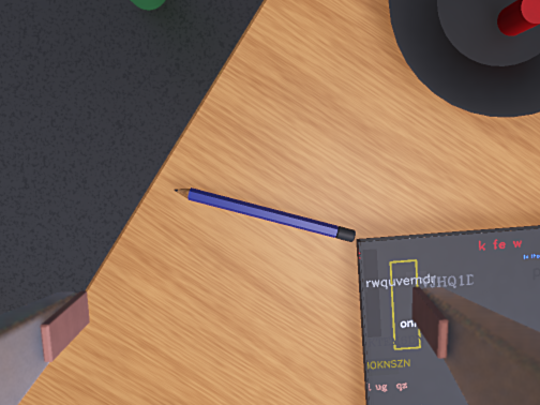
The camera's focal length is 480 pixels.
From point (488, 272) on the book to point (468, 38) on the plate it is 15.1 cm.
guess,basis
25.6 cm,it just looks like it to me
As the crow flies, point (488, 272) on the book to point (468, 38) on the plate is 15.1 cm.
